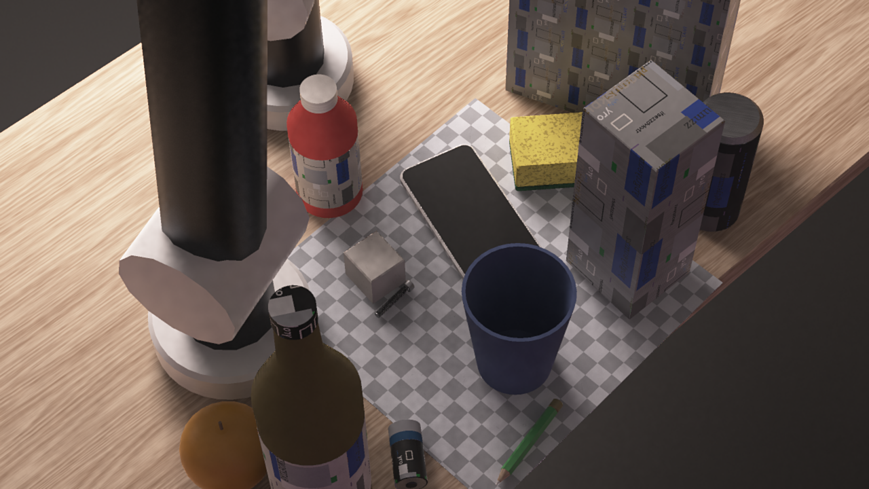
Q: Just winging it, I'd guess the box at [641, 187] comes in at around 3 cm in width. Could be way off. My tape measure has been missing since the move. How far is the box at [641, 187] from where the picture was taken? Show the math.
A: True size ≈ 10.7 cm
Edge pixels: (575, 174), (705, 204)
Size in pixels = √((705 − 575)² + (204 − 174)²) = 133 px
Focal length ≈ 1580 px
Depth = focal length × true size ÷ size in pixels = 1580 × 10.7 ÷ 133 = 127.1 cm
